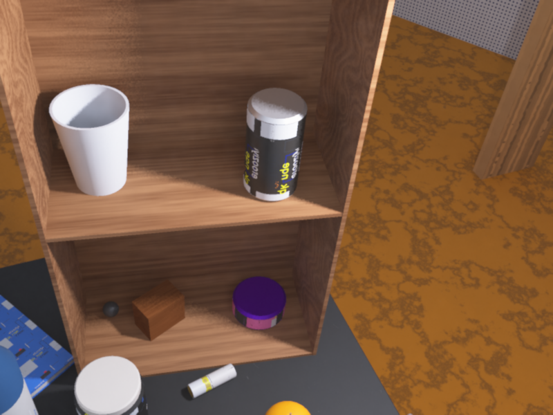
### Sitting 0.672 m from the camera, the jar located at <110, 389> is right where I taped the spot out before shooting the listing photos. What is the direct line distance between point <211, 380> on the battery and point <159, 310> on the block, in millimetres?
110 mm

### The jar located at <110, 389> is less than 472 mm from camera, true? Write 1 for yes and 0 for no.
0

